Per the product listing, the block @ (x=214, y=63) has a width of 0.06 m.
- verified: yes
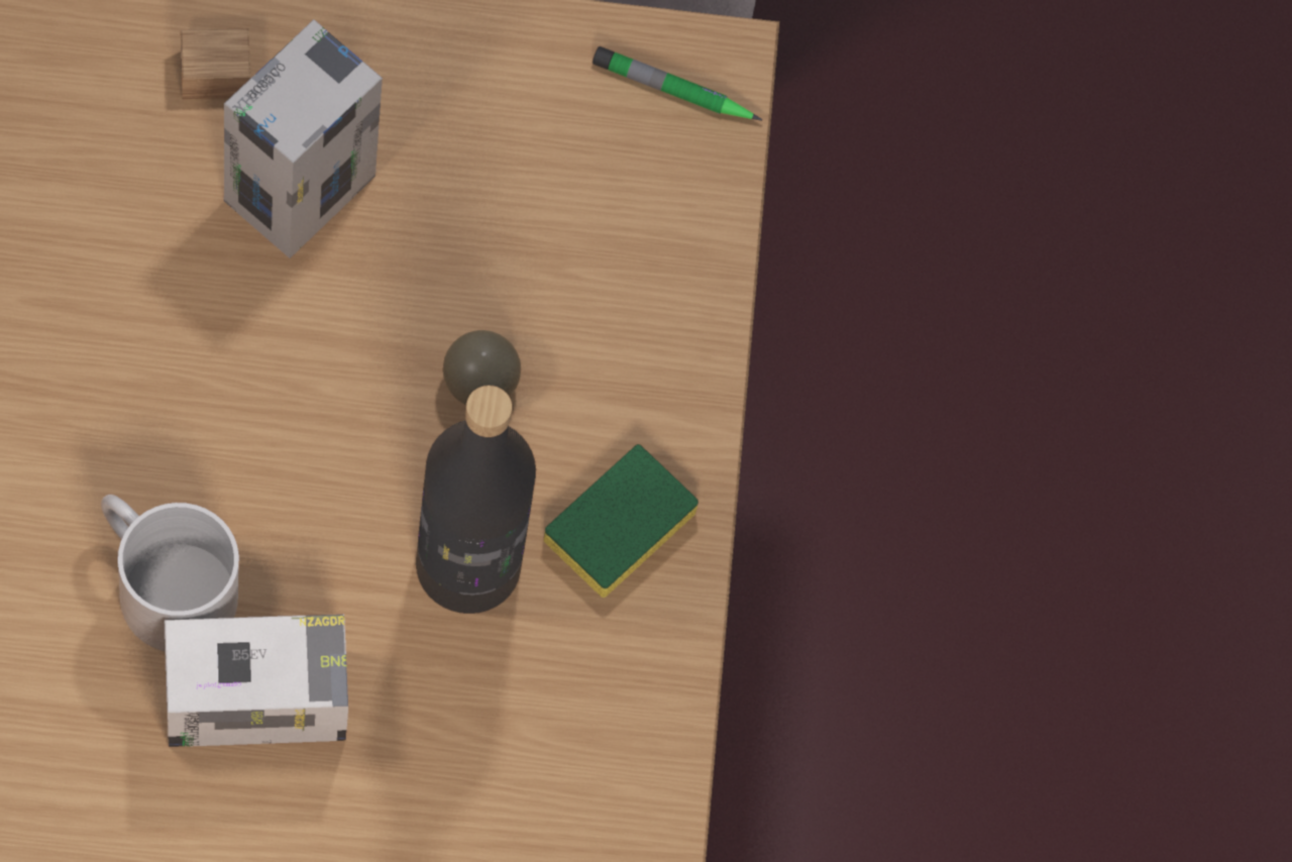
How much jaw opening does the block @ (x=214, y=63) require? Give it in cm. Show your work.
True span = 6.0 cm (as stated)
Answer: 6.0 cm
